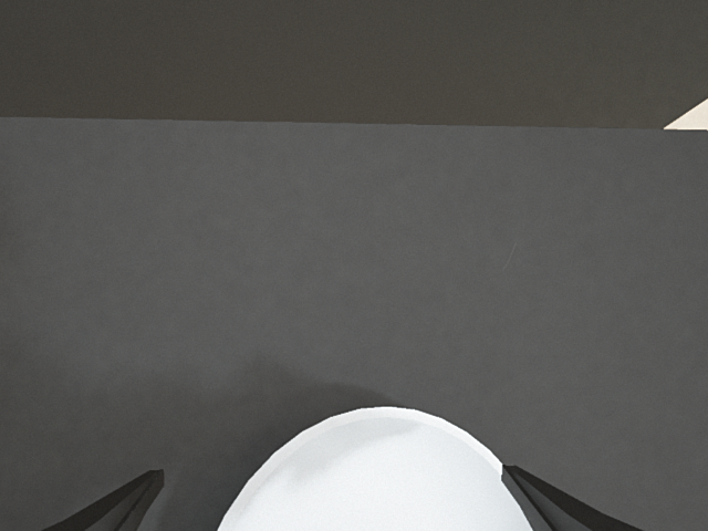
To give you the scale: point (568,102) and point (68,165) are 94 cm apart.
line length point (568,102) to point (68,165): 94 cm
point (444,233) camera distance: 20.1 cm
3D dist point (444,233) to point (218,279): 10.5 cm
